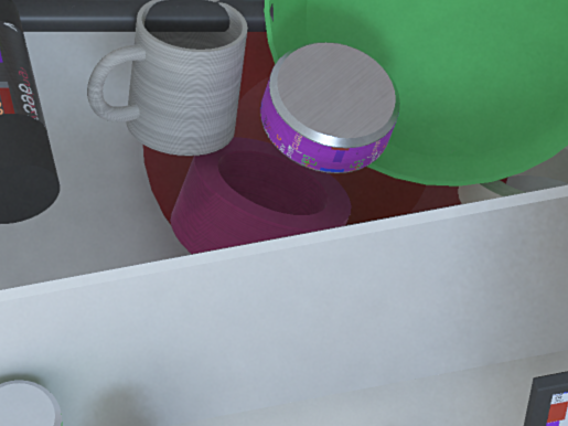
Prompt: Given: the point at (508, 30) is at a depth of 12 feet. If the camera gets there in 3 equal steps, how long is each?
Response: 4 feet

